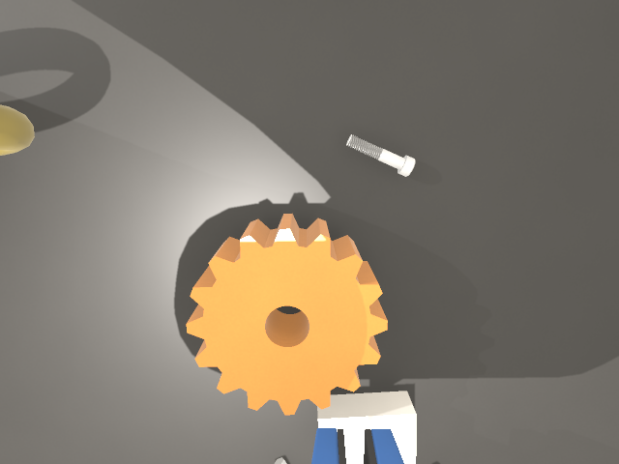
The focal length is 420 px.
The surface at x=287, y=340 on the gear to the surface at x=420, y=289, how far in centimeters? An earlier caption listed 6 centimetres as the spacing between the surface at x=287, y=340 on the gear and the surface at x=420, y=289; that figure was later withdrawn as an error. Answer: Roughly 5 centimetres
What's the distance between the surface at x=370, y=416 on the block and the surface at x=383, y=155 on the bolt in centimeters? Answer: Roughly 9 centimetres
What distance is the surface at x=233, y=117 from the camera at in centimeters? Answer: Roughly 13 centimetres
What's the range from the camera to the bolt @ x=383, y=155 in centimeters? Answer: Roughly 13 centimetres
